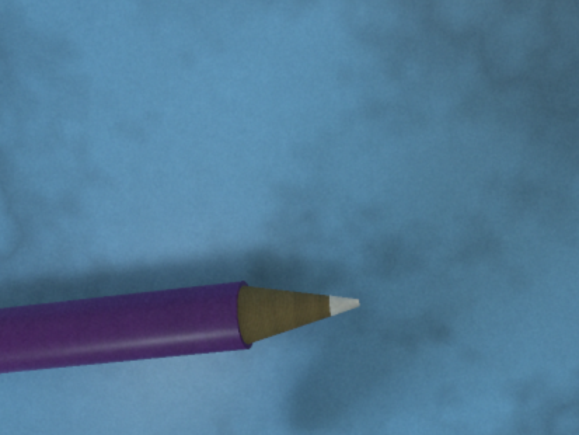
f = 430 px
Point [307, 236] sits 0.079 m from the camera.
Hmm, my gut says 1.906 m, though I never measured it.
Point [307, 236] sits 0.079 m from the camera.
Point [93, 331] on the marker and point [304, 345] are 0.039 m apart.
